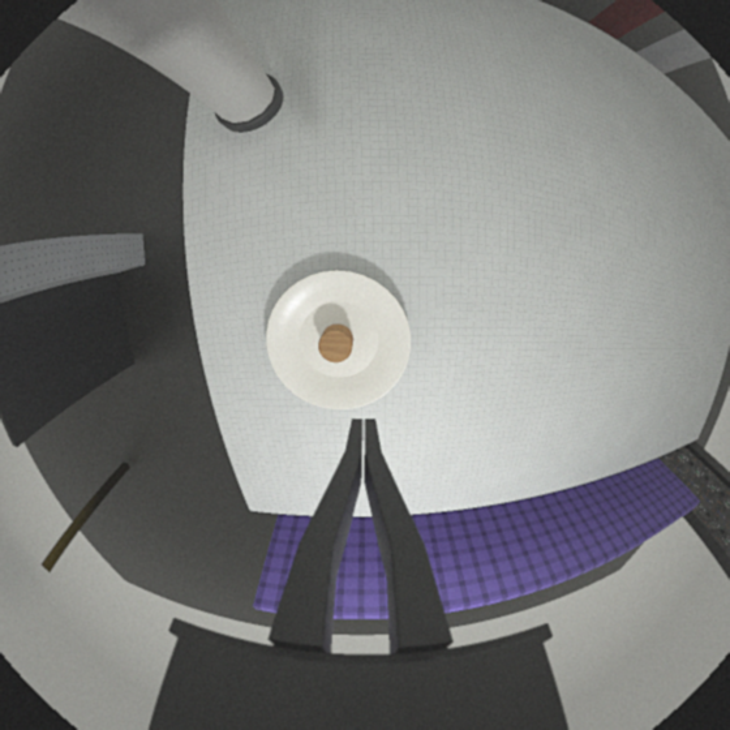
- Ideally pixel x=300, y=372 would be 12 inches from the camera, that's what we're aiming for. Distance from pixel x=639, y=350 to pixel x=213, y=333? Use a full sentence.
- In the real scene, pixel x=213, y=333 and pixel x=639, y=350 are separated by 28.3 inches, point to point.
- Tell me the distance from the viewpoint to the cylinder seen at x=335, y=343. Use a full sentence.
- The camera depth at the cylinder seen at x=335, y=343 is 12.9 inches.
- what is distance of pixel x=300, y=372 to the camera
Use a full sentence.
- Seen from the camera, pixel x=300, y=372 lies at a depth of 14.5 inches.
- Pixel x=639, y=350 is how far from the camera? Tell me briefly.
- Along the camera's viewing axis, pixel x=639, y=350 is 14.3 inches out.
